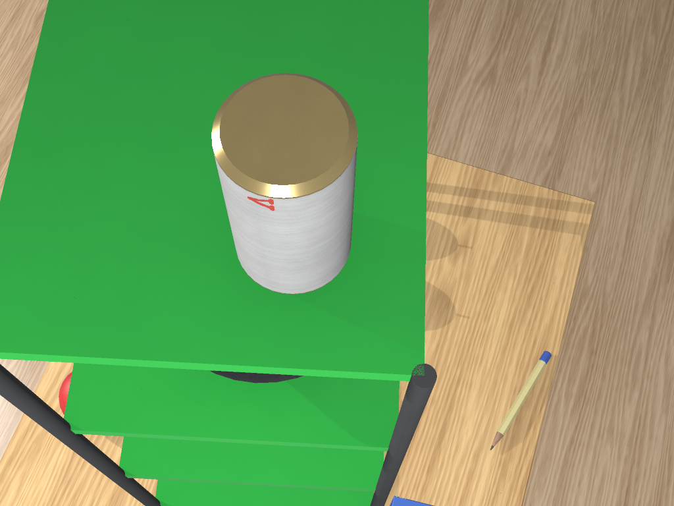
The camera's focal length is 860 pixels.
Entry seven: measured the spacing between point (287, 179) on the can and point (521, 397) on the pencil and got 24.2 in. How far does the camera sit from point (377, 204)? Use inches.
16.6 in
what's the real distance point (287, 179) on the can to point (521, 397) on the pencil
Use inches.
24.2 in
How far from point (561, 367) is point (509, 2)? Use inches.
33.2 in
